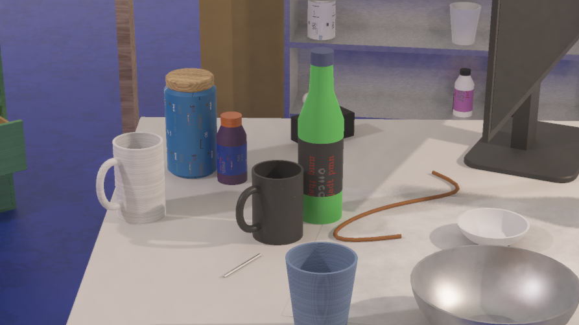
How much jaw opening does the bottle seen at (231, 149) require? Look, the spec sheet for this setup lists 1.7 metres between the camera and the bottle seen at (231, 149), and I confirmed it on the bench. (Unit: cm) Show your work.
Depth ≈ 170.0 cm (your figure)
Edge pixels: (216, 148), (246, 148)
Span in the image = 246 - 216 = 30 px
Focal length ≈ 1230 px
Actual span = depth · span in the image / focal length = 170.0 · 30 / 1230 = 4.1 cm
